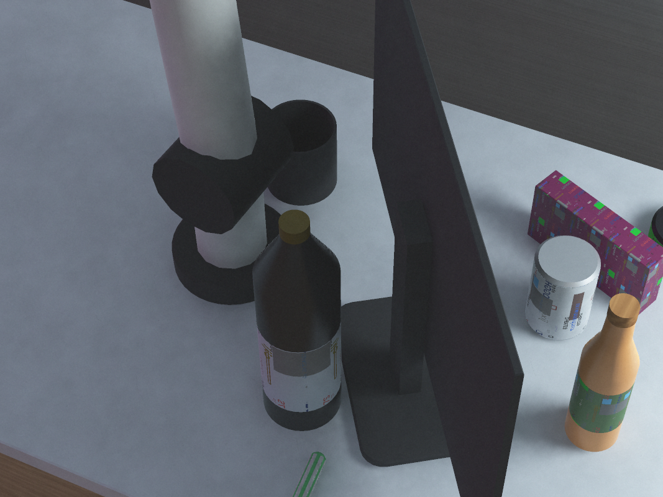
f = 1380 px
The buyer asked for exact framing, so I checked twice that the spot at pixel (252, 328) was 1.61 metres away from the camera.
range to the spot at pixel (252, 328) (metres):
1.61
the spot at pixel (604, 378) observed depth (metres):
1.39
